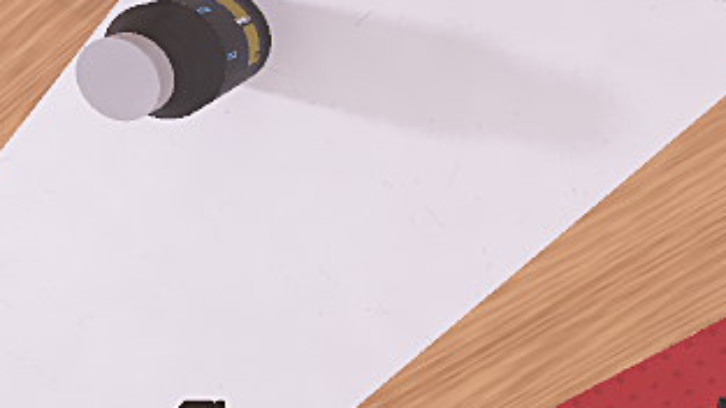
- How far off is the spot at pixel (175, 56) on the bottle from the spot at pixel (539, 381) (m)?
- Roughly 0.285 m.
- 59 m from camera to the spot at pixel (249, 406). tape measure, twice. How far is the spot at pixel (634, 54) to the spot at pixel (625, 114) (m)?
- Roughly 0.032 m.
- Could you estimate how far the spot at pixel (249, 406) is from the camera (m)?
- About 0.462 m, going by the photo. Is 59 m a typo?
